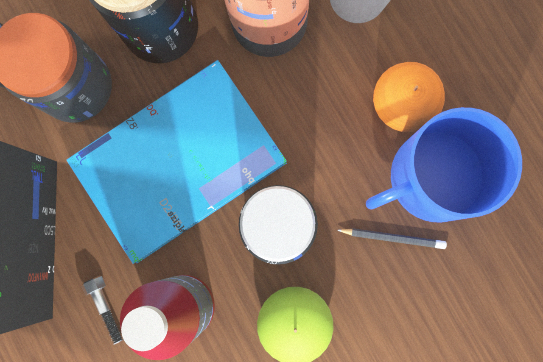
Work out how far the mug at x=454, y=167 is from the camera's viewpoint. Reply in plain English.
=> 62.9 cm from the camera.
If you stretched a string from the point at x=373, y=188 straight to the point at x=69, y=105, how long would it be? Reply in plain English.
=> I'd say 29.3 cm.
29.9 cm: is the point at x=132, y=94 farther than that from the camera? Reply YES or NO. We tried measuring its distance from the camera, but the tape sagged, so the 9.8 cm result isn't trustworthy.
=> YES
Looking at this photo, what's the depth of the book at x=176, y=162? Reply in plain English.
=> Roughly 62.5 cm.
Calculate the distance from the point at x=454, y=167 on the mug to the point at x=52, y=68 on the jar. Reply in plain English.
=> They're about 37.5 cm apart.
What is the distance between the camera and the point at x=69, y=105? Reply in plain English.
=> Roughly 58.3 cm.
